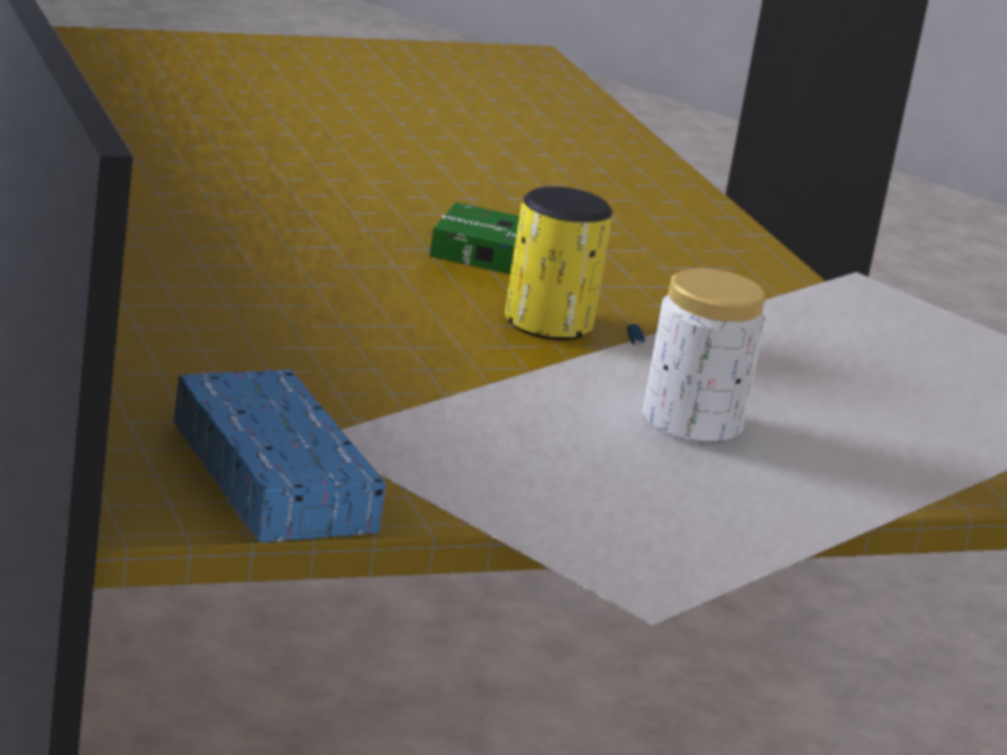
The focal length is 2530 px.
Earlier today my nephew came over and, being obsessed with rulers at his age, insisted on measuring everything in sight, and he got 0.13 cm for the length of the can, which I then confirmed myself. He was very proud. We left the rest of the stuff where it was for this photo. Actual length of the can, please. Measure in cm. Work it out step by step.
0.13 cm can't be right, so I'll go by the picture.
Distance from the camera ≈ 206.6 cm
Edge pixels: (545, 339), (570, 188)
Apparent size = √((570 − 545)² + (339 − 188)²) = 153 px
Actual size = distance from the camera × apparent size ÷ focal length = 206.6 × 153 ÷ 2530 = 12.5 cm
